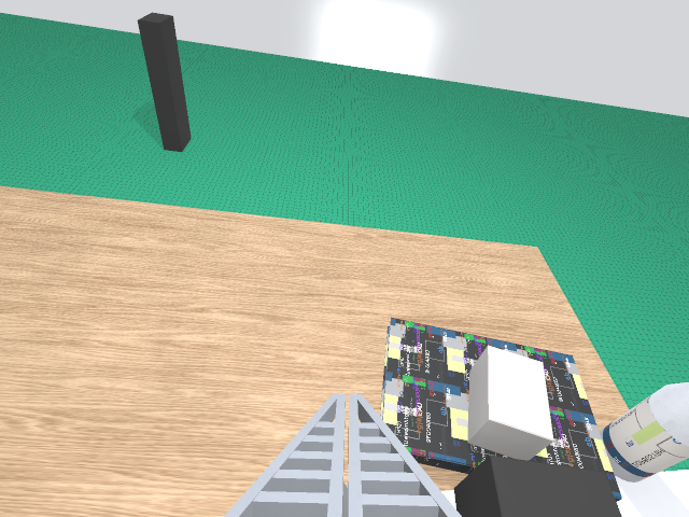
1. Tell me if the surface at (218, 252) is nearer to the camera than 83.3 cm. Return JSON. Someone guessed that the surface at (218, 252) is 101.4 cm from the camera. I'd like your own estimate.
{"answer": true}
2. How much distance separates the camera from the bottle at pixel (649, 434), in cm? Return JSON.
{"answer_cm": 31}
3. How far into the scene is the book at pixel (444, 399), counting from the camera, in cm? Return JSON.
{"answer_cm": 36}
